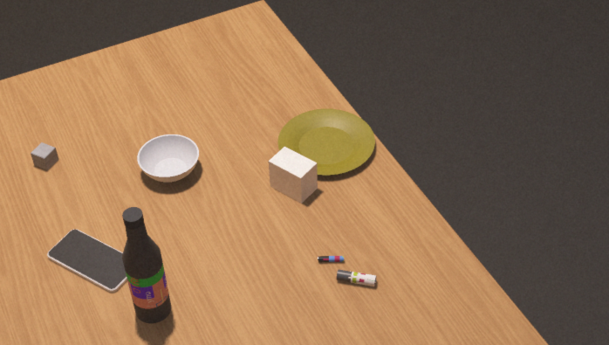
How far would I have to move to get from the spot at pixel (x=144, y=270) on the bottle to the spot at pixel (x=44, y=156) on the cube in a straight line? Approximately 45 centimetres
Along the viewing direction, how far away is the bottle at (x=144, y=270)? Approximately 146 centimetres
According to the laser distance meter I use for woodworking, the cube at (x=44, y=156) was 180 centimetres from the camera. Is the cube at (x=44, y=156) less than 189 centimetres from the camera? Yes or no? Yes
